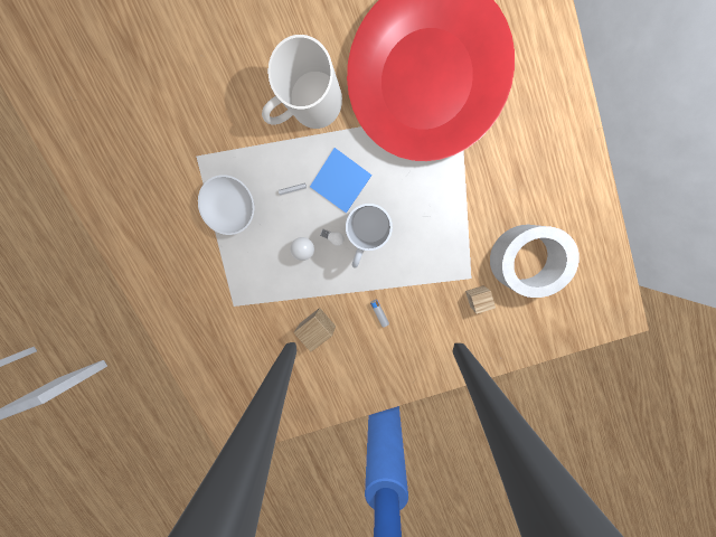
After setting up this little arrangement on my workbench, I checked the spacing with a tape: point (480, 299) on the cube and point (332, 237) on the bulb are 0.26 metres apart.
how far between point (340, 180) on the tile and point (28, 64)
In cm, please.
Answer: 54.3 cm
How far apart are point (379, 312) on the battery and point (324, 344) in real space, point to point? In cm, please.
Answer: 12.5 cm
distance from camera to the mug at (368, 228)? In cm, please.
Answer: 45.6 cm
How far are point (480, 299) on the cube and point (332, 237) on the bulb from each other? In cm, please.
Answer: 26 cm
